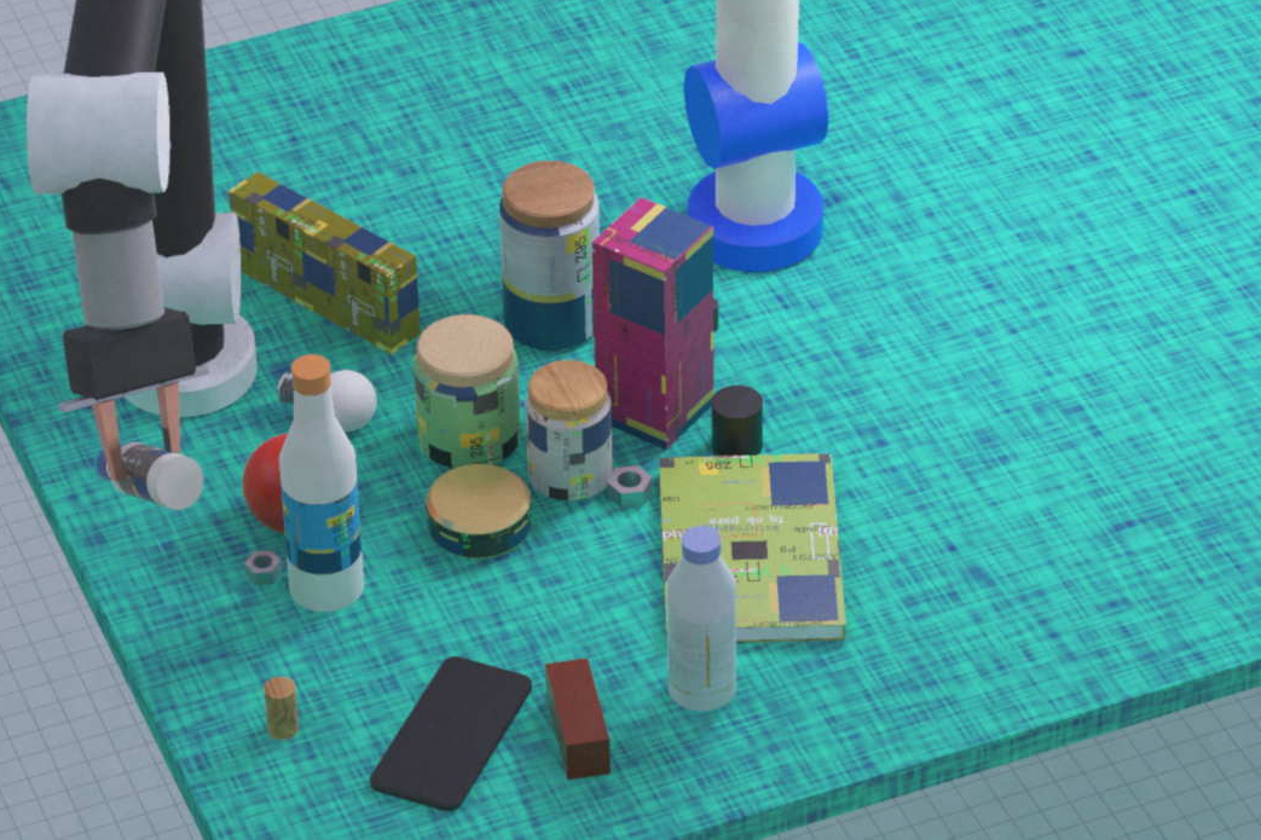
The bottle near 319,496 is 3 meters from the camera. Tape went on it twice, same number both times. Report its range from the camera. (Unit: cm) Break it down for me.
Distance from the camera ≈ 300.0 cm, as given
Answer: 300.0 cm
